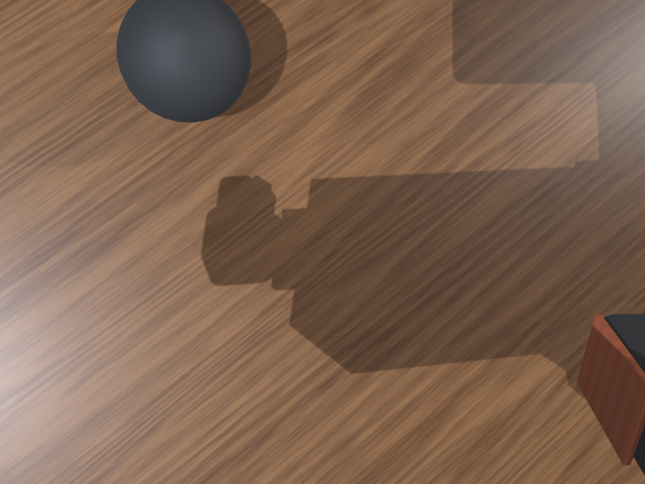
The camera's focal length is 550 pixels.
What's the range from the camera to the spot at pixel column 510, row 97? It's 21.5 cm away.
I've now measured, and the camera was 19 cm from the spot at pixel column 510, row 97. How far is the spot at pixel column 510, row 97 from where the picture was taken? From what you told me, 19 cm.
